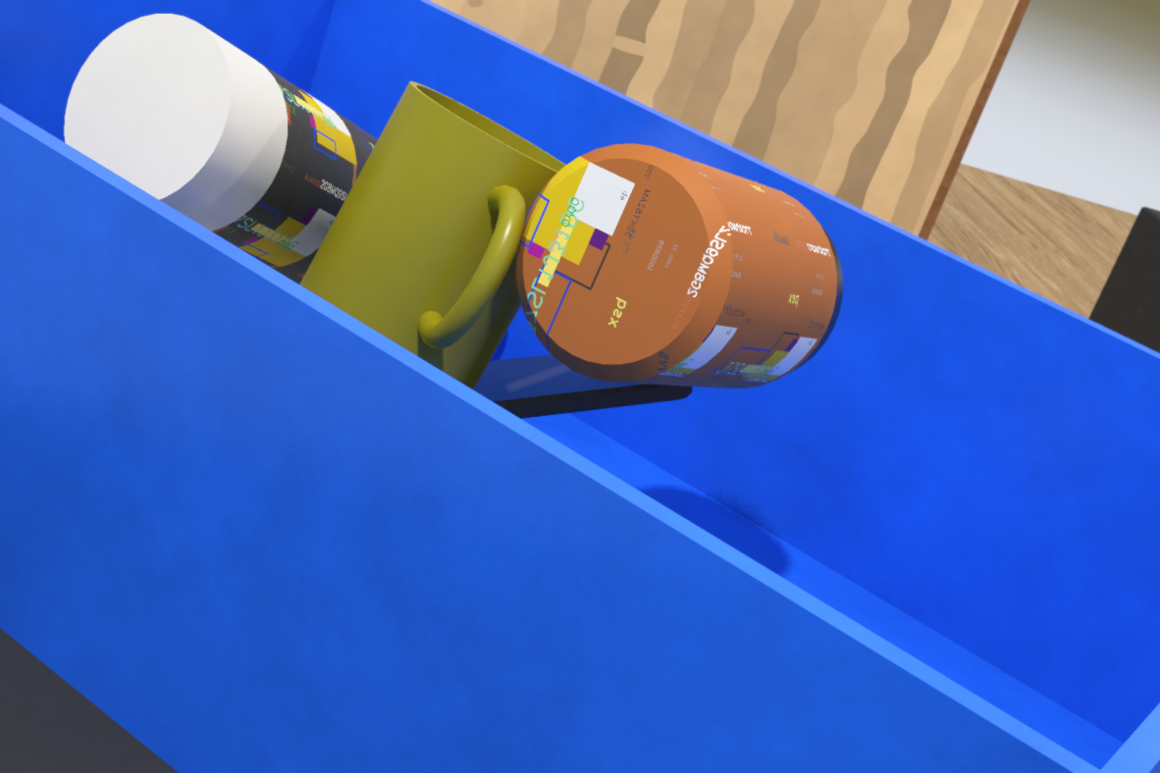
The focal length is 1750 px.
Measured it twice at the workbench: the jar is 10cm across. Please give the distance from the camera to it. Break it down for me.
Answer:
Real span = 10.0 cm (given)
Endpoints: (641, 383), (716, 169)
Span in the image = sqrt((716 - 641)^2 + (383 - 169)^2) = 227 px
Depth = focal length * real span / span in the image = 1750 * 10.0 / 227 = 77.1 cm
